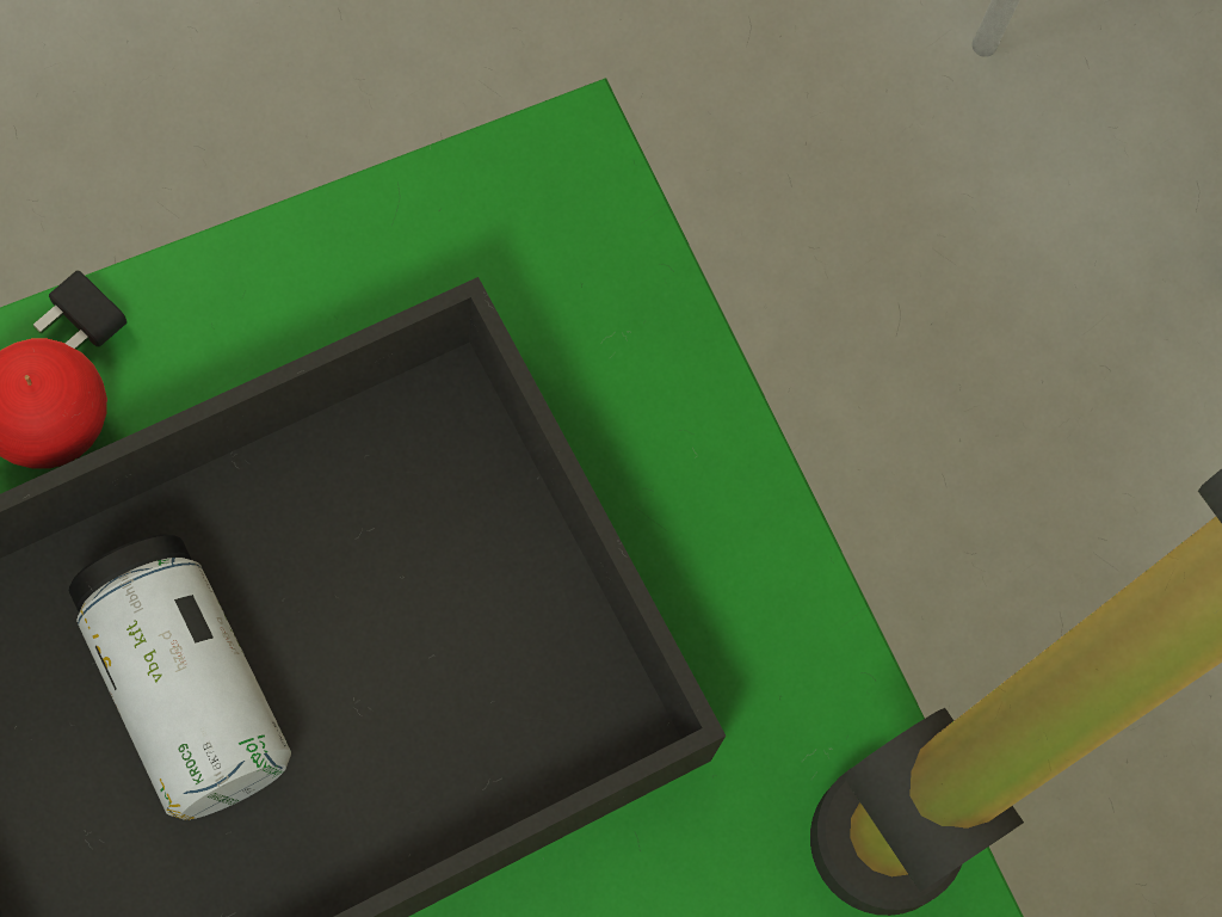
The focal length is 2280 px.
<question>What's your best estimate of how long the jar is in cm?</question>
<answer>15 cm</answer>
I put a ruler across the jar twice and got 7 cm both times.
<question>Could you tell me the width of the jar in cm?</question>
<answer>7 cm</answer>
